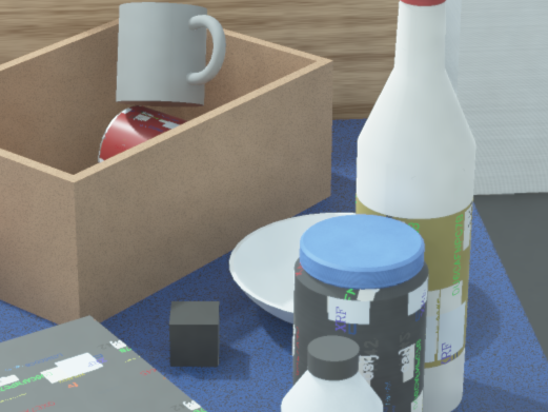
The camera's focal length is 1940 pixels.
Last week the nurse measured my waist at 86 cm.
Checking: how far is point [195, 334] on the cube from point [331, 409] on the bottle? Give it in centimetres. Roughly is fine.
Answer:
25 cm.
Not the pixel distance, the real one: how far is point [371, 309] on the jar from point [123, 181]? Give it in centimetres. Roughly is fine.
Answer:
29 cm.
